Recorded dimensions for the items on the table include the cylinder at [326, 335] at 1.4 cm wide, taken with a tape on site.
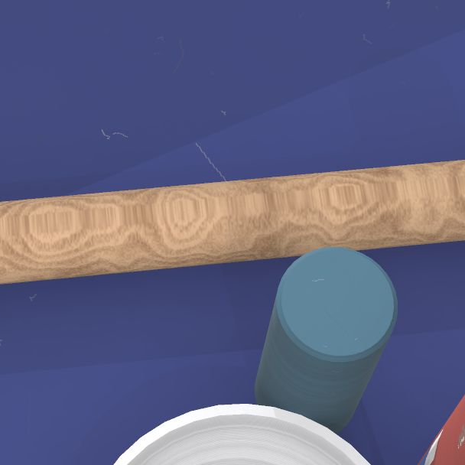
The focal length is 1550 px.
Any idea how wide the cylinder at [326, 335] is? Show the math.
Real size ≈ 1.4 cm (given)
No estimate is needed, so the answer is 1.4 cm.
